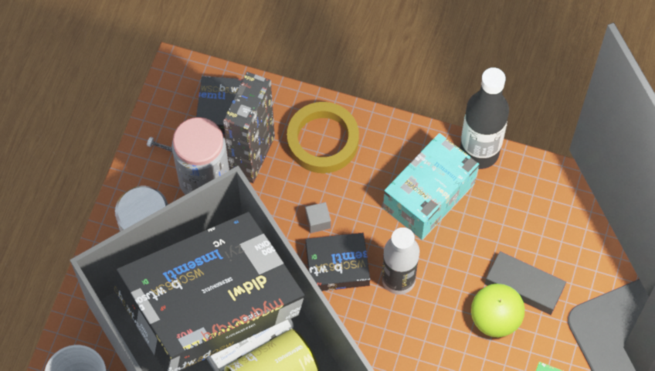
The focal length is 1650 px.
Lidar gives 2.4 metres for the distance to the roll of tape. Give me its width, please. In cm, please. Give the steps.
Distance from the camera = 240.0 cm (your figure)
Edges: (287, 137), (358, 137)
Span in the image = 358 − 287 = 71 px
Actual span = distance from the camera × span in the image / focal length = 240.0 × 71 / 1650 = 10.3 cm
